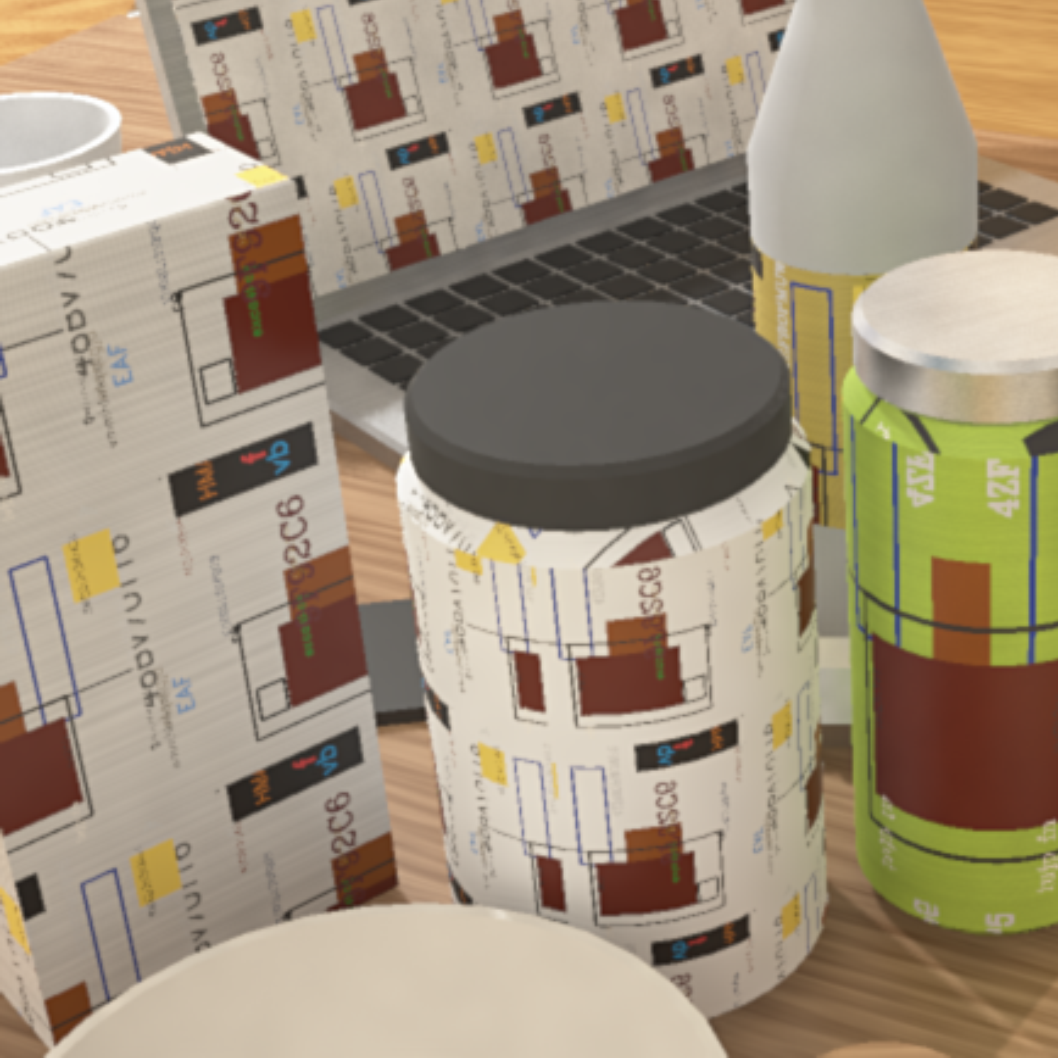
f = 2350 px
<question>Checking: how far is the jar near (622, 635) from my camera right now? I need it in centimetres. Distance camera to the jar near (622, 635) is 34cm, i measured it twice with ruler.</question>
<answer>34cm.</answer>
